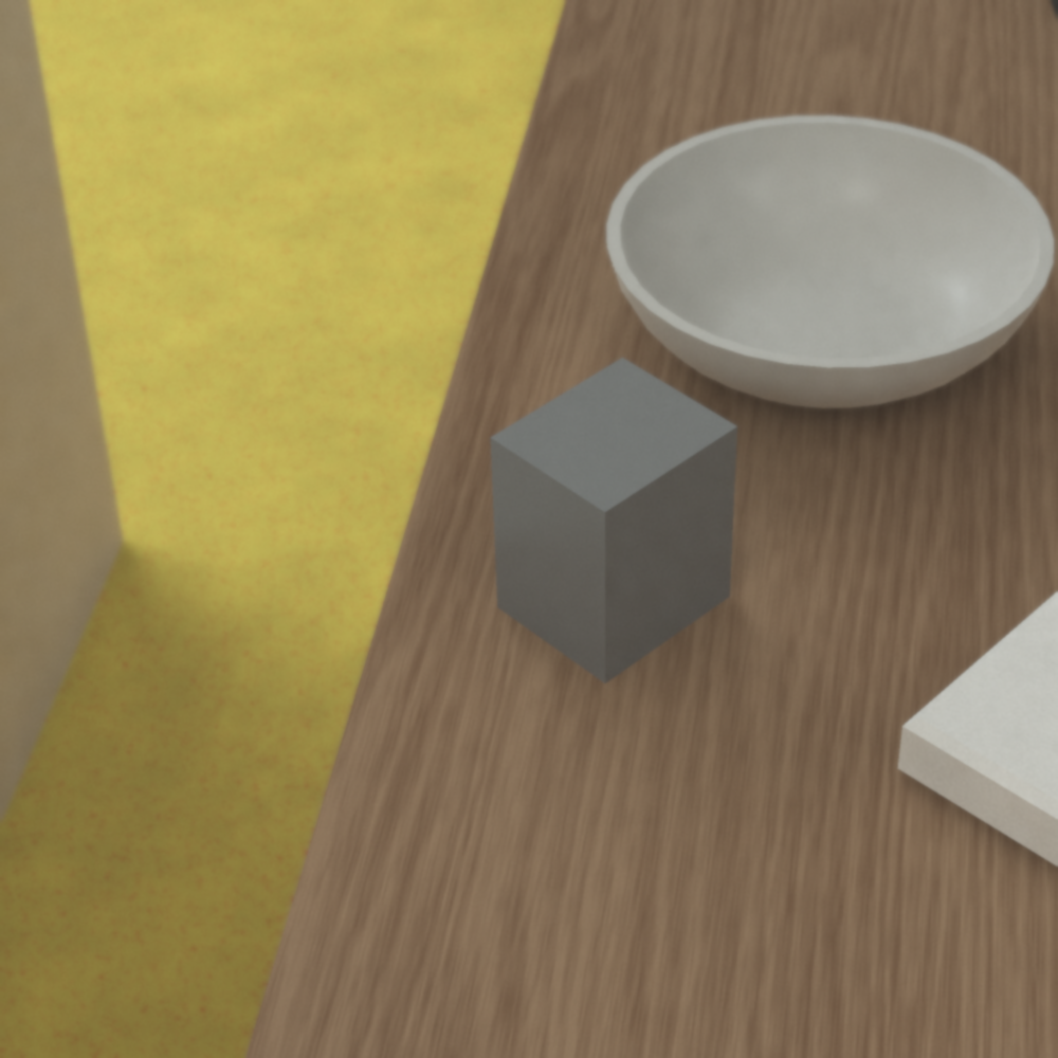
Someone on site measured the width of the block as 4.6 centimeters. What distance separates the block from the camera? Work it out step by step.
True size = 4.6 cm (your figure)
Endpoints: (494, 520), (732, 520)
Apparent size = 732 - 494 = 238 px
Focal length ≈ 2440 px
Distance from the camera = focal length * true size / apparent size = 2440 * 4.6 / 238 = 47.2 cm
